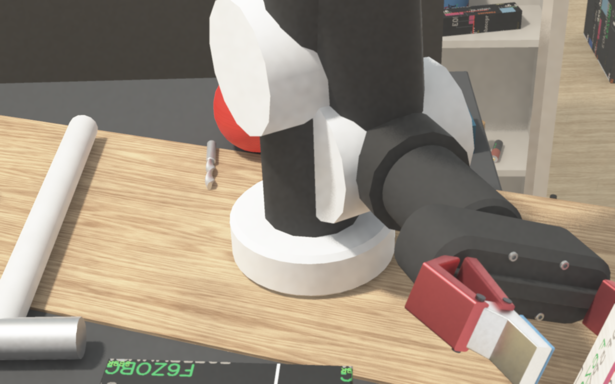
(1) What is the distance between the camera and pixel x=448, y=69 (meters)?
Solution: roughly 2.088 m
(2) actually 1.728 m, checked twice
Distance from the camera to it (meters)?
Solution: 1.728 m
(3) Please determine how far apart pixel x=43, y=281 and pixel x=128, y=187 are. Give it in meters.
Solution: roughly 0.106 m
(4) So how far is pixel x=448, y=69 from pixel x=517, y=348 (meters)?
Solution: roughly 1.401 m
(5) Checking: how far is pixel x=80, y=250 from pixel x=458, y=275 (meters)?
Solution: roughly 0.292 m
